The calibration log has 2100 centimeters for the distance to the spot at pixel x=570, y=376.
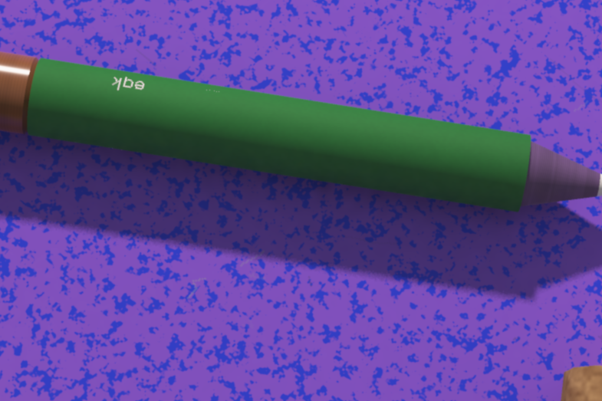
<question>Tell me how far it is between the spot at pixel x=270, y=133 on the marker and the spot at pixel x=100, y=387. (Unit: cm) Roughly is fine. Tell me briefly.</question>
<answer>About 6 centimeters, straight-line.</answer>
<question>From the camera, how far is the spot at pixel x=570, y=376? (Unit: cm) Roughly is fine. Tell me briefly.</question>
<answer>That 2100 centimeters doesn't fit this picture. I'd estimate 42 centimeters.</answer>
